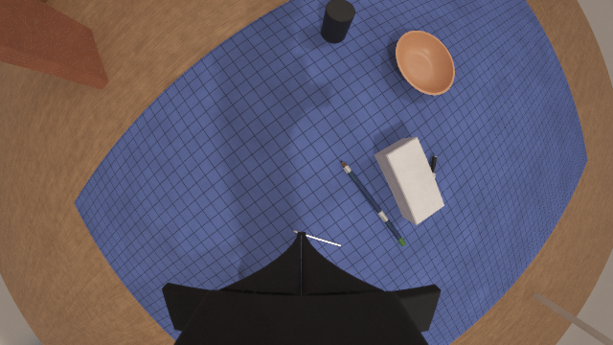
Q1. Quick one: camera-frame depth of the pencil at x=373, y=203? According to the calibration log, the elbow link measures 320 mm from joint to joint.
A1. 277 mm

